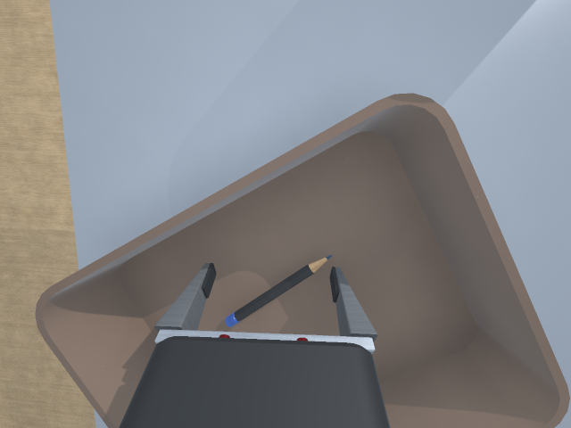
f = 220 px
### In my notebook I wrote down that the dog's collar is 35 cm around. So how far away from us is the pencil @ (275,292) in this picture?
14.4 cm.

